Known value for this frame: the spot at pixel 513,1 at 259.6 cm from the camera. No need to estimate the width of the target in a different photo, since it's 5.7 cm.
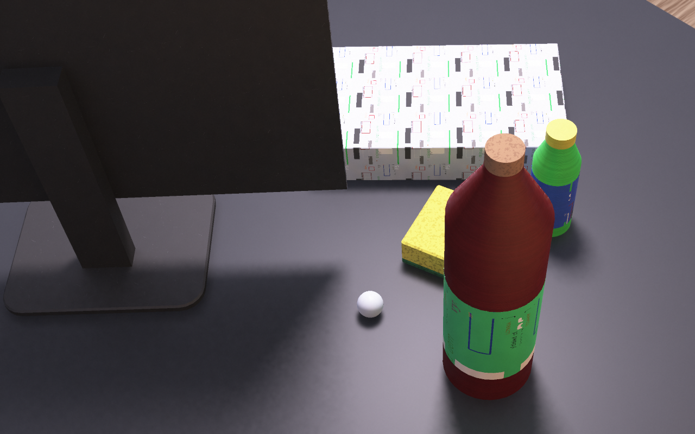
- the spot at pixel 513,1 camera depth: 259.6 cm.
